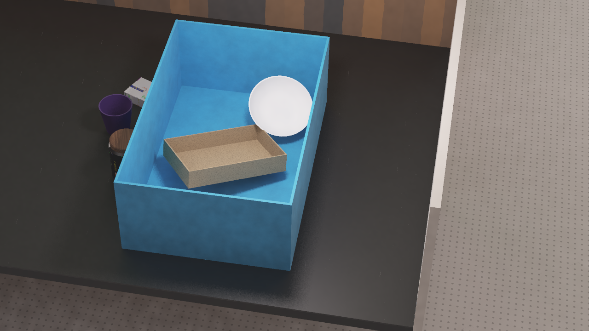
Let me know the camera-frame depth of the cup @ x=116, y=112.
About 3.06 meters.
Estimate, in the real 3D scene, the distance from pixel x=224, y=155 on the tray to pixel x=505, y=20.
About 1.9 meters.
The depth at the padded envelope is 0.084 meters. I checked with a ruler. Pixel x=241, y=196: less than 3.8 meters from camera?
Yes.
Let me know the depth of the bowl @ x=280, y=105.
About 3.05 meters.
